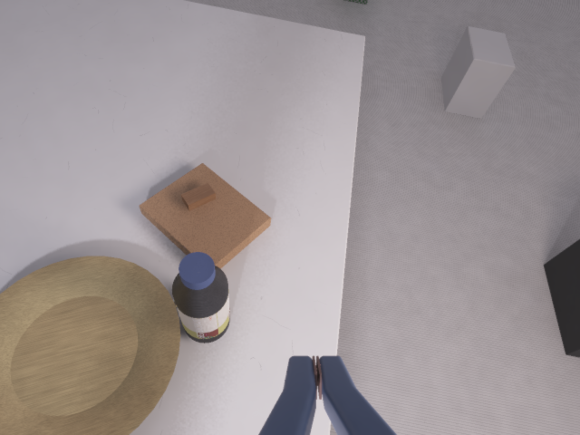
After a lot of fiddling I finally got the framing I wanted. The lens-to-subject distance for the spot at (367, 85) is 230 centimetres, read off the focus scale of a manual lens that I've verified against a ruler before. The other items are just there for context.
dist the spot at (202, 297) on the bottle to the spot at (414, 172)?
174.3 centimetres

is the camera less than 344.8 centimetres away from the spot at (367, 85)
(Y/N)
Y

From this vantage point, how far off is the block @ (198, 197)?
54 centimetres

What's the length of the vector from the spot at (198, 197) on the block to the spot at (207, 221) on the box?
3.7 centimetres

